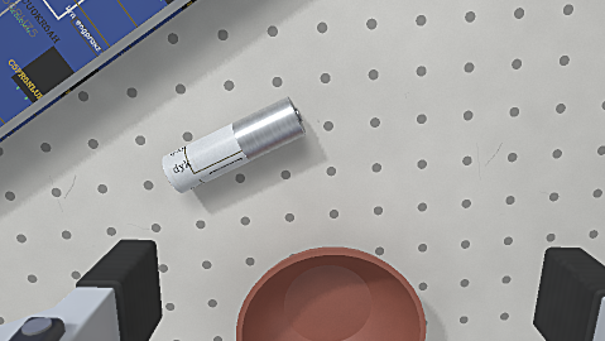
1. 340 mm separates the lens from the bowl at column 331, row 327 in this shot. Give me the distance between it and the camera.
Based on your figure, 340 mm.
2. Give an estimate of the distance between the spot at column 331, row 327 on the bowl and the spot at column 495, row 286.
It comes to 132 mm.
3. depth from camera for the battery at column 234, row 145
280 mm from the camera.
